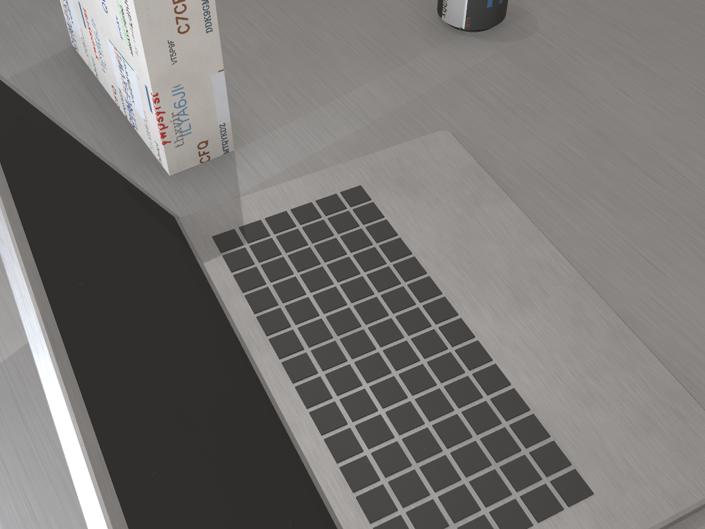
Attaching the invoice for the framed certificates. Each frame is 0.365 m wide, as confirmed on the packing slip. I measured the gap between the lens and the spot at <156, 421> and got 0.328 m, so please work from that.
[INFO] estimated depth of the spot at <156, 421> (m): 0.328
